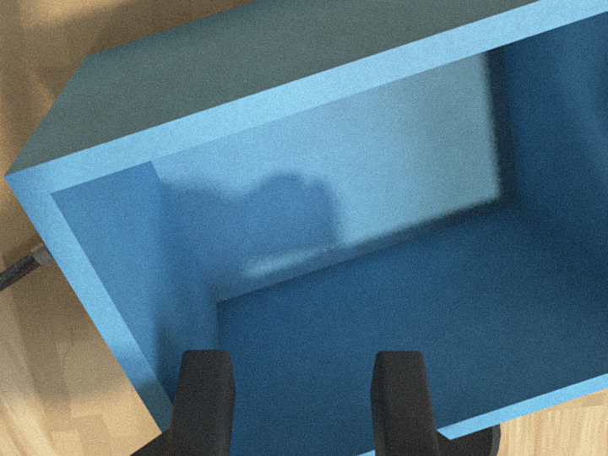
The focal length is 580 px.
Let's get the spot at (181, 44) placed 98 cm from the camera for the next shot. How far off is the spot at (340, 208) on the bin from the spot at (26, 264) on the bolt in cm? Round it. 10
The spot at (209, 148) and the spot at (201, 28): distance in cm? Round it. 4
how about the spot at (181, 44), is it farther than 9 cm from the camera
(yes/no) yes
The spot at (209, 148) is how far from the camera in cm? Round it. 17
